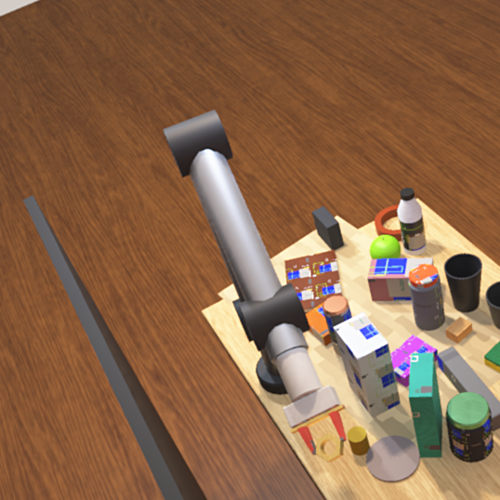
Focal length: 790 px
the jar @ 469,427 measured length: 0.13 metres
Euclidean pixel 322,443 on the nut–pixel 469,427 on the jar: 0.27 metres
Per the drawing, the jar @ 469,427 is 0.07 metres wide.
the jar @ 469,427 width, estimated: 0.07 metres
